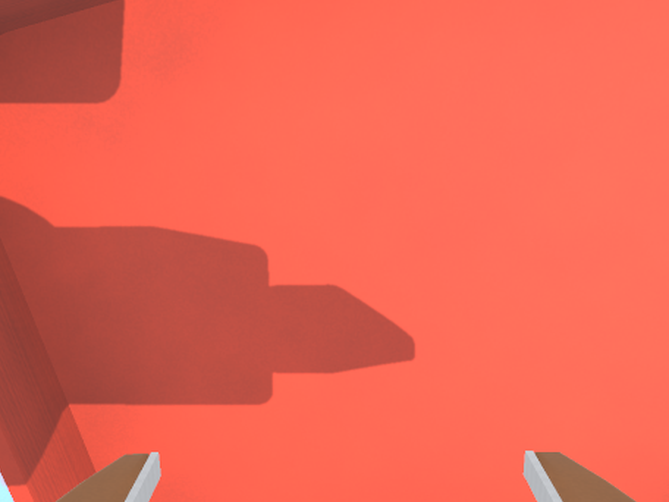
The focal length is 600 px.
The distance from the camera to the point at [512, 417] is 173 mm.
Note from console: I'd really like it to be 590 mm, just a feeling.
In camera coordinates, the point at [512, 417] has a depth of 173 mm.
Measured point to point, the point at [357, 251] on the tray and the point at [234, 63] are 57 mm apart.
